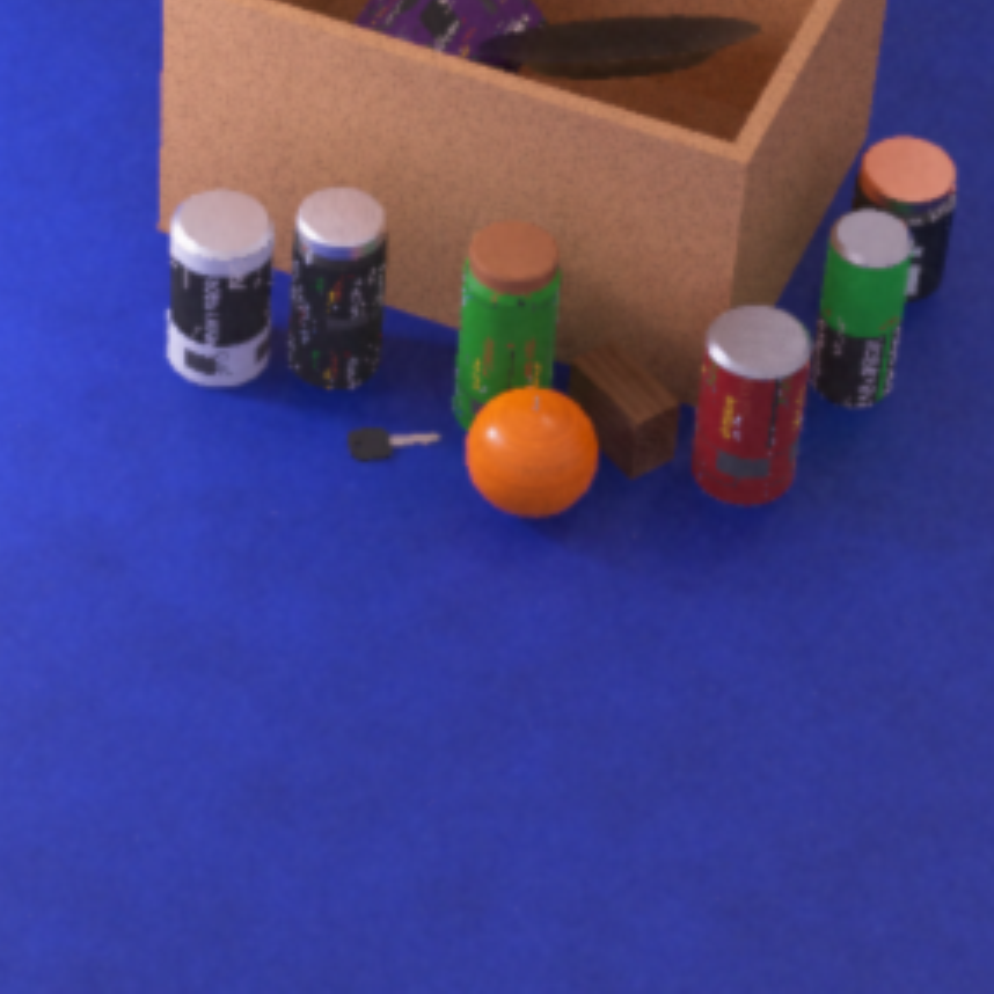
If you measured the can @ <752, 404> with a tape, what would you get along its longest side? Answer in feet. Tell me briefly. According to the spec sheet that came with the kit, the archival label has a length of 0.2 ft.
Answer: Estimated 0.4 ft.
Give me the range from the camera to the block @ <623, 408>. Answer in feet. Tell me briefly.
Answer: 10.8 ft, roughly.
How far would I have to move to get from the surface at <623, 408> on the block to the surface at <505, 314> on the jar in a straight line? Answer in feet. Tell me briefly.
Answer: ~0.3 ft
